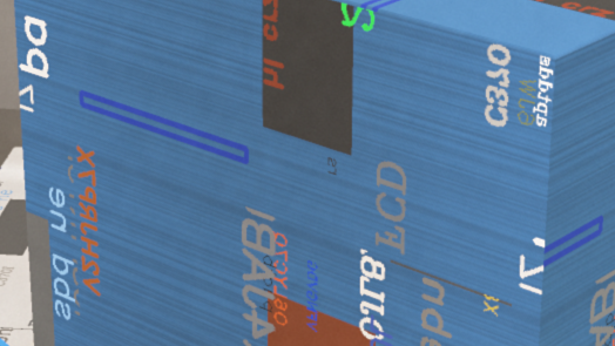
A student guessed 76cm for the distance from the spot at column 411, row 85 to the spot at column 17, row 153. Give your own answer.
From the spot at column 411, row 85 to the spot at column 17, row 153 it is 69.2cm.
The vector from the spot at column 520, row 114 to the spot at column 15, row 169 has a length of 69.6cm.
